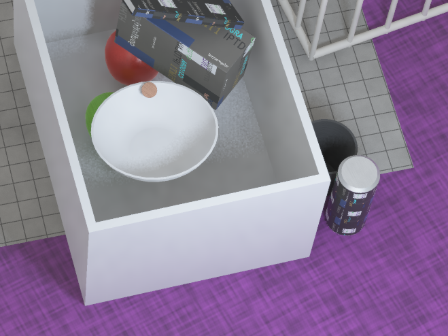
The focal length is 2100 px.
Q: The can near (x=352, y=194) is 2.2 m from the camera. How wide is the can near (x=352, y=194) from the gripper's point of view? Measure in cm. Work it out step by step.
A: Distance ~ 220.0 cm (given)
Edge pixels: (332, 189), (372, 201)
Size in pixels = sqrt((372 - 332)**2 + (201 - 189)**2) = 42 px
Physical size = distance * size in pixels / focal length = 220.0 * 42 / 2100 = 4.4 cm
